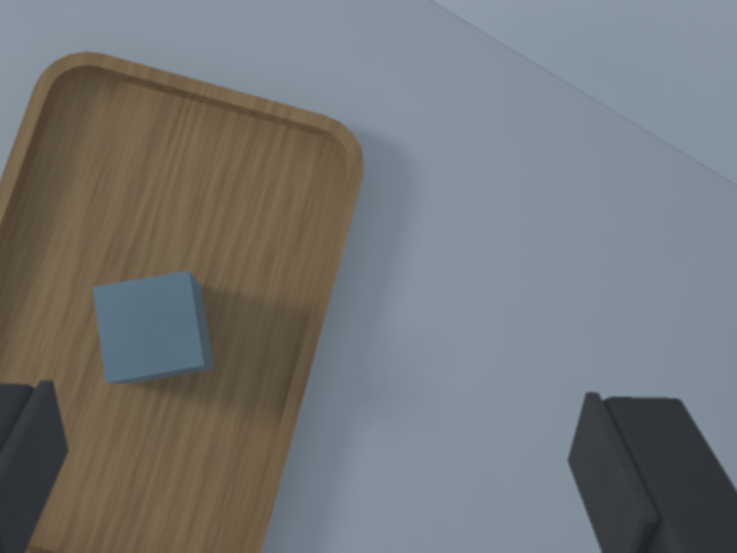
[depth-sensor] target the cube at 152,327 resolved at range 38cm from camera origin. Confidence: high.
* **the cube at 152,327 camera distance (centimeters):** 38
